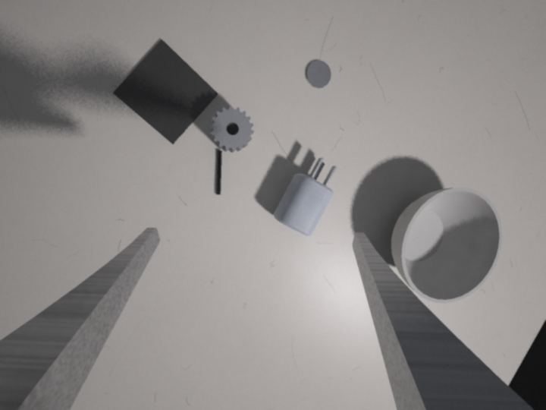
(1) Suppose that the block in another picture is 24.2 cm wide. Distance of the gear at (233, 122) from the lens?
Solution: I'd estimate 17.8 cm.
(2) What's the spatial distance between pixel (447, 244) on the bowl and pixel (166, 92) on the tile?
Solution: That's roughly 27.2 cm.
